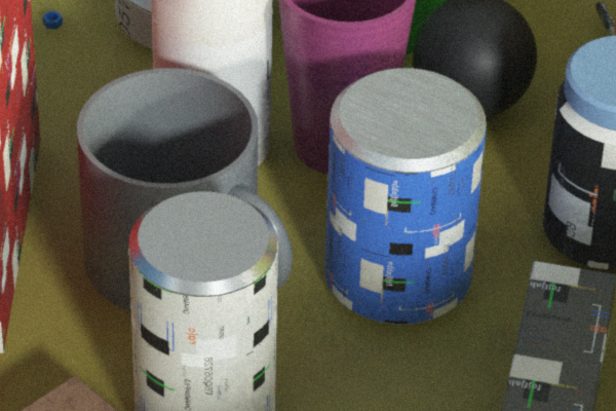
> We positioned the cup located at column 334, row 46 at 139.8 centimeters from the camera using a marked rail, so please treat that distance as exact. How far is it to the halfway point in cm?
It works out to 69.9 centimeters.
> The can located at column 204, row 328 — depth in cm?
123.1 centimeters.
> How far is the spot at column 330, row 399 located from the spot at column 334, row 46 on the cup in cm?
I get 20 centimeters.
